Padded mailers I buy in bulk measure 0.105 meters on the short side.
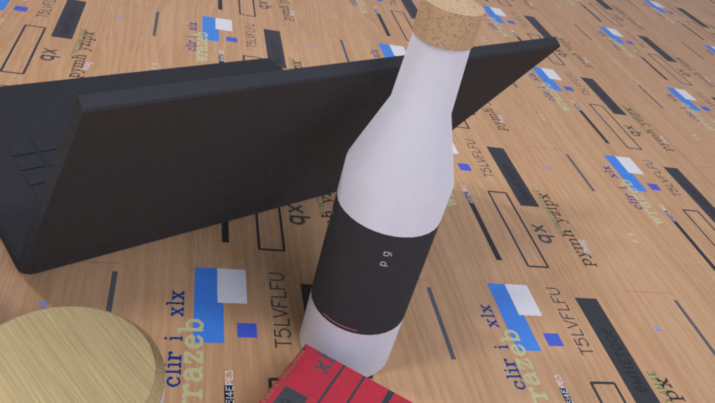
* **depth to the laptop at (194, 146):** 0.344 meters.
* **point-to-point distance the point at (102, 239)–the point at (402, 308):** 0.192 meters.
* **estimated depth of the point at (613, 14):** 1.249 meters.
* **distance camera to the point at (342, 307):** 0.385 meters.
